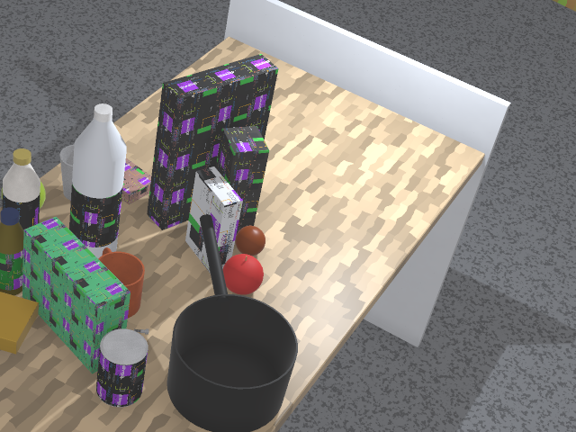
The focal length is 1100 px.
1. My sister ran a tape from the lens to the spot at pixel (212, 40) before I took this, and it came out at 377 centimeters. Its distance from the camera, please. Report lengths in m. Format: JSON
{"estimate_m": 3.77}
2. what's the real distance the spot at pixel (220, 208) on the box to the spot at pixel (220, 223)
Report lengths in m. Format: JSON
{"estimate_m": 0.03}
